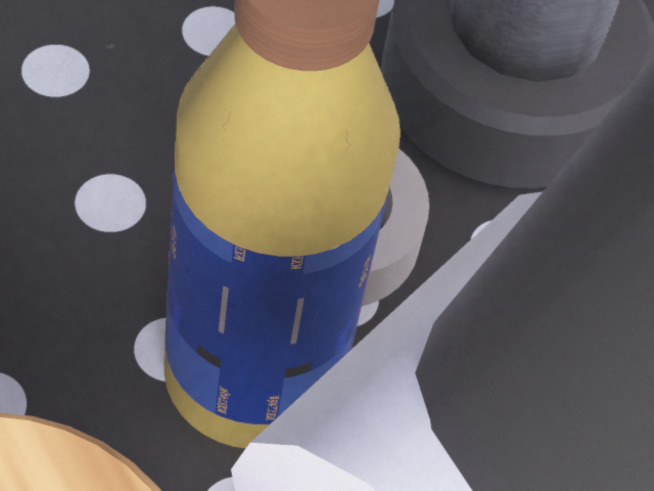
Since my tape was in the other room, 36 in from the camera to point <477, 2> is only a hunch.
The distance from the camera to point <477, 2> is 20 in.
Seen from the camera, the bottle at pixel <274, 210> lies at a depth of 15 in.
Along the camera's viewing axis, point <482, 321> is 10 in out.
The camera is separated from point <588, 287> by 9 in.
